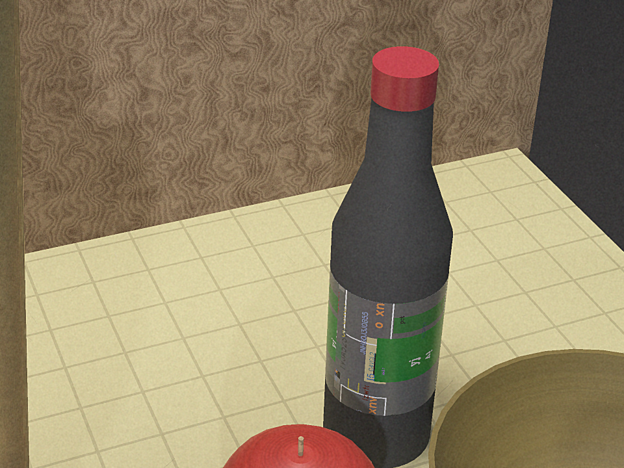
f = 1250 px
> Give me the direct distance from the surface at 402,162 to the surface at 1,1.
roughly 27.3 cm
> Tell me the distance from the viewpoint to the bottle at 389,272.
roughly 59.8 cm
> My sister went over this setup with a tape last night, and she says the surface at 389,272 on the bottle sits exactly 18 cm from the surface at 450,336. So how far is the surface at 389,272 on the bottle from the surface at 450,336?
18 cm
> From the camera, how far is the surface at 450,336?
roughly 76.1 cm
